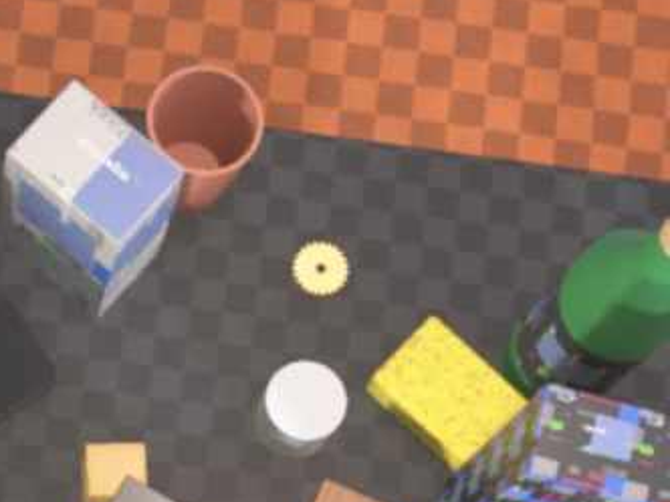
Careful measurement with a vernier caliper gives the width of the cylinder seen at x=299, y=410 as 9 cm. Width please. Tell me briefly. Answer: That's given as 9 cm.
